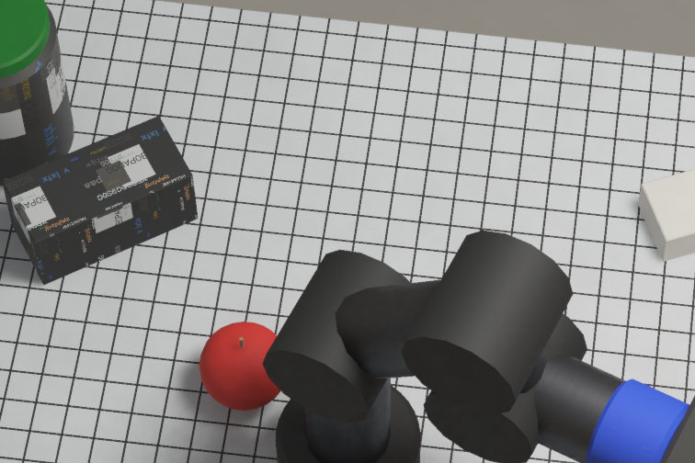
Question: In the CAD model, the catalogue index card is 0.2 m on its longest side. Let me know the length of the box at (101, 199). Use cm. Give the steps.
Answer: Distance ≈ 192.8 cm
Edge pixels: (17, 235), (184, 163)
Span in pixels = sqrt((184 - 17)^2 + (235 - 163)^2) = 182 px
Focal length ≈ 2790 px
Real span = distance * span in pixels / focal length = 192.8 * 182 / 2790 = 12.6 cm
